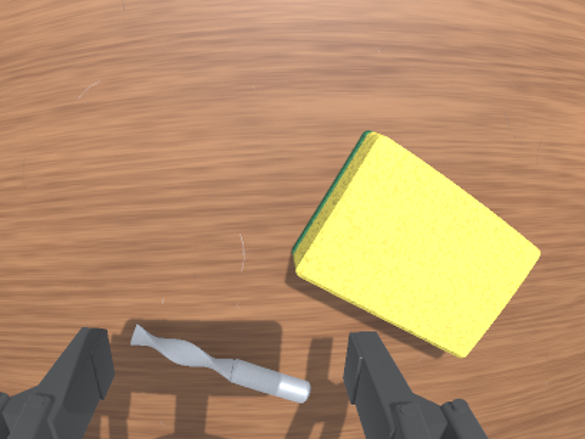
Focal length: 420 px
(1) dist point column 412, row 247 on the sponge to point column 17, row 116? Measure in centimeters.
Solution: 17.5 cm.
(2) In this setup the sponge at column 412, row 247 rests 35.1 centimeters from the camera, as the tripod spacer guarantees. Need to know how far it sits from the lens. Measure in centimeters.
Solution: 35.1 cm.
